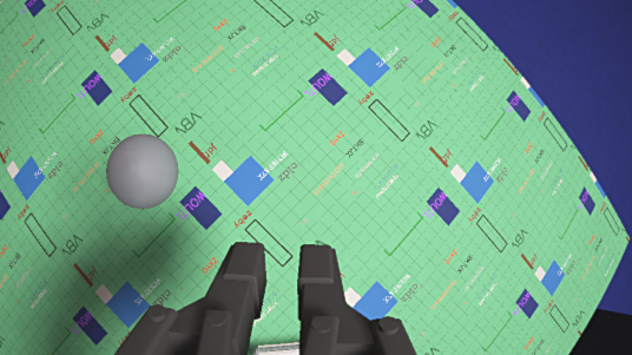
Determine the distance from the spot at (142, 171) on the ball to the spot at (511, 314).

I'd say 0.36 metres.

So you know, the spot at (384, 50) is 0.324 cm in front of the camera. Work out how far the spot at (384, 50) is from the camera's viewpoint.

It looks closer to 0.324 metres, so I'd double-check that 0.324 cm.

